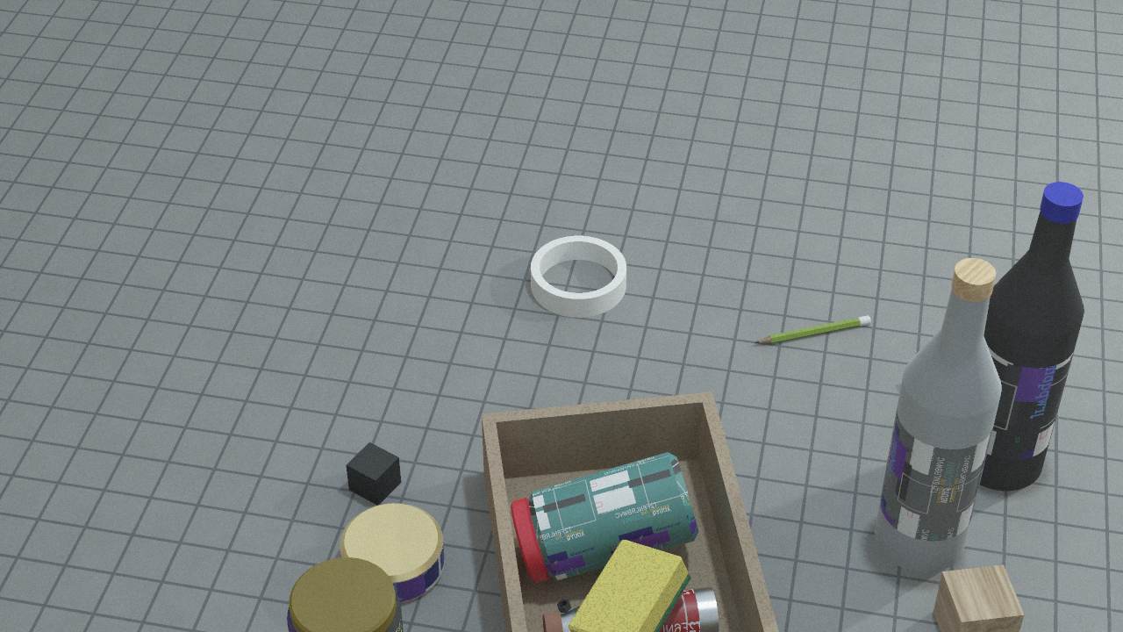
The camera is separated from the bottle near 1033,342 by 4.7 feet.
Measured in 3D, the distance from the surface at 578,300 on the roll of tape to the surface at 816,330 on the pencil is 0.7 feet.
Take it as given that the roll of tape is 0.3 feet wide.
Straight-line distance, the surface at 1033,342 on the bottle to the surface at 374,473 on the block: 1.8 feet.
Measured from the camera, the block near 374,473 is 5 feet away.
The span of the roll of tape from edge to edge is 0.3 feet.
